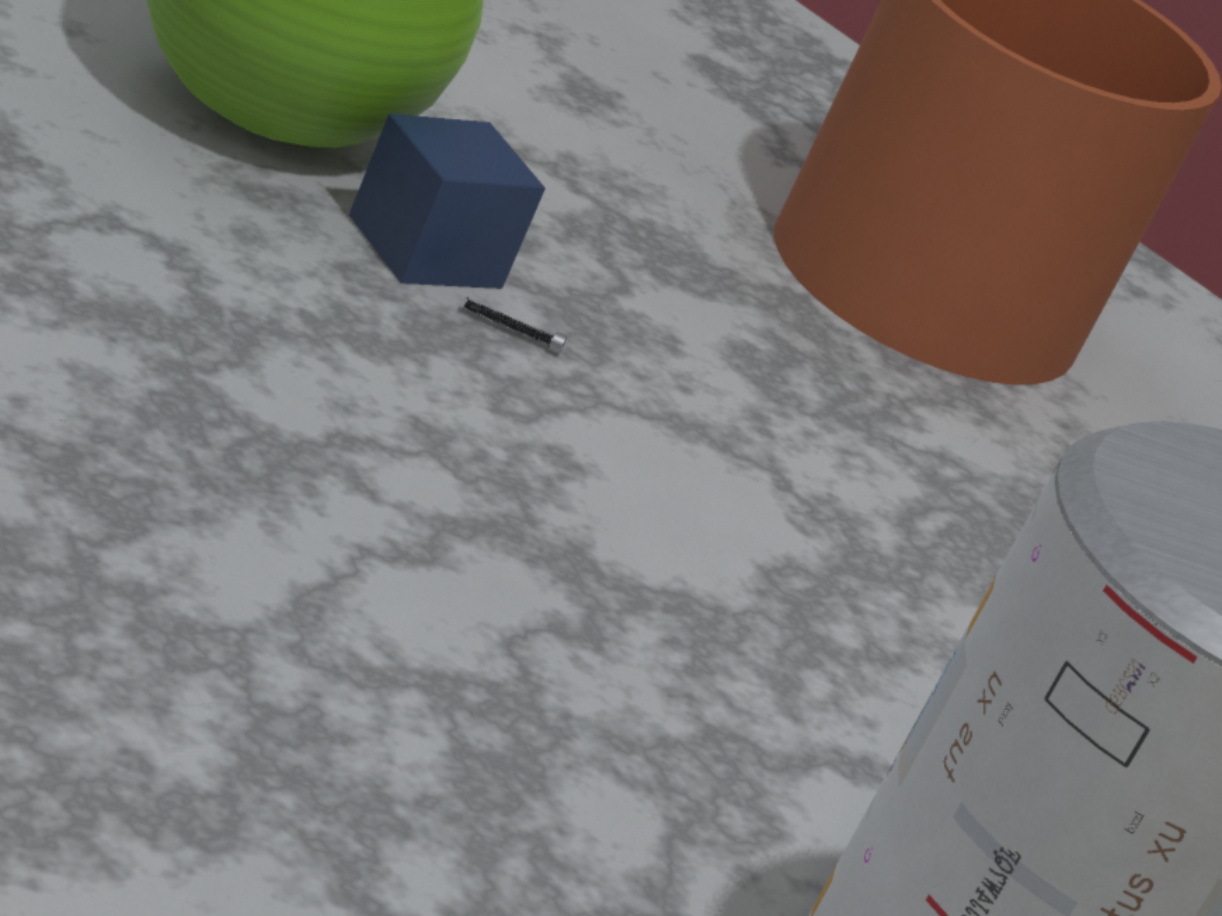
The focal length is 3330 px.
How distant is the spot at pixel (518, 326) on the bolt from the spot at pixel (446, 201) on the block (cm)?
3.1 cm
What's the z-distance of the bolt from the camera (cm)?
72 cm
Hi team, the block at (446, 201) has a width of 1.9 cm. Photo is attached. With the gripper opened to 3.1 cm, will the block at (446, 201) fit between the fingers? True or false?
true
